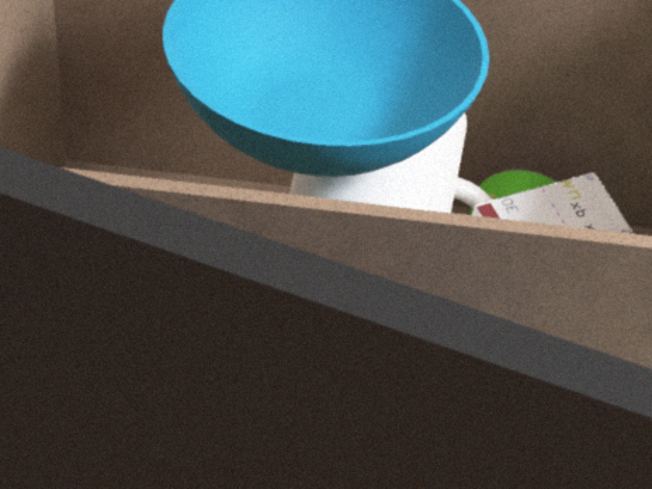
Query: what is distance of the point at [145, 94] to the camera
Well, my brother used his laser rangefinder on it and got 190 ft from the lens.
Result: That 190 ft doesn't fit this picture. I'd estimate 6.3 ft.
